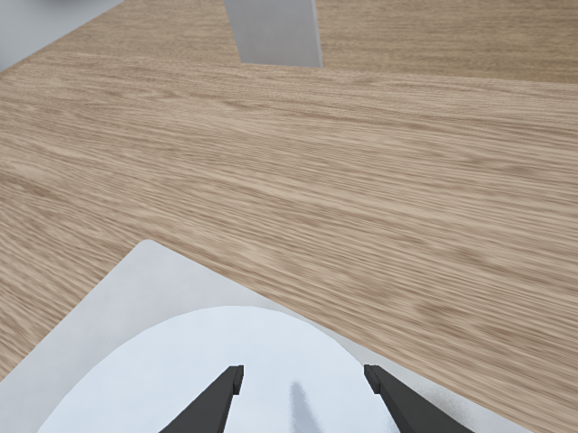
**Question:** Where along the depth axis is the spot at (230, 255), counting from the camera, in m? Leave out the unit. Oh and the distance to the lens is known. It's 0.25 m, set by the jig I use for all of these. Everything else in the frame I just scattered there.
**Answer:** 0.25

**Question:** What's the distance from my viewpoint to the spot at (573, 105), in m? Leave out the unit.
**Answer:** 0.284

